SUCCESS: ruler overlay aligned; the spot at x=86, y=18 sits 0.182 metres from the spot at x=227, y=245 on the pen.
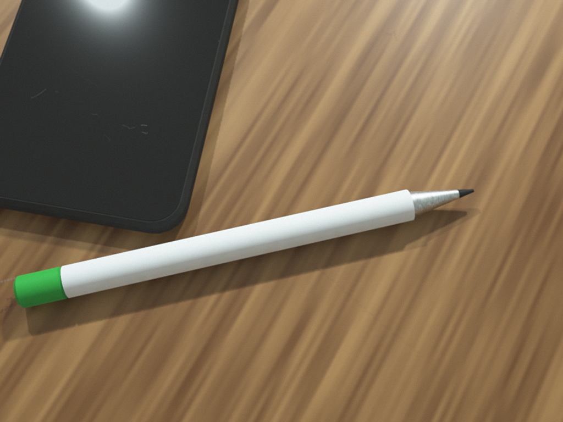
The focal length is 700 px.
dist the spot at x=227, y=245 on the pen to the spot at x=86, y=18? 0.182 metres
